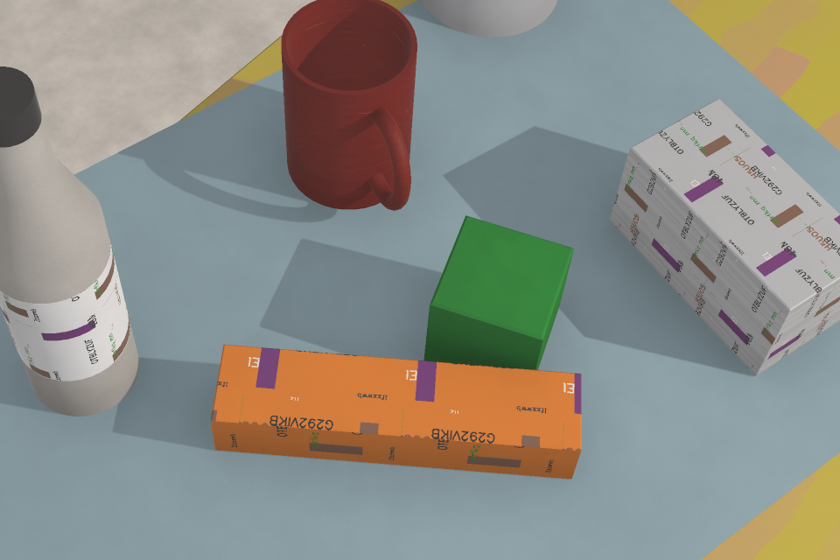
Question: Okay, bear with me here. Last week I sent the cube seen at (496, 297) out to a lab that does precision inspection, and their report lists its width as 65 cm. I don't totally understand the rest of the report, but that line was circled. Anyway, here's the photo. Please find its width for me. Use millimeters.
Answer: I think there's been a mix-up: it looks like 65 mm, not 65 cm.

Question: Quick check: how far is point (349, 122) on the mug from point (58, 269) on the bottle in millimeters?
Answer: 201 mm

